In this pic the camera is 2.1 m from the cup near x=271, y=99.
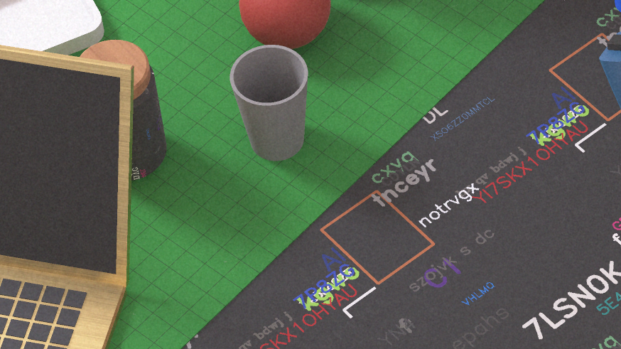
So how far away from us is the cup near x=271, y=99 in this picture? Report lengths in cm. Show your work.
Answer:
Distance = 210.0 cm (given)
There's nothing to calculate: the depth is 210.0 cm.
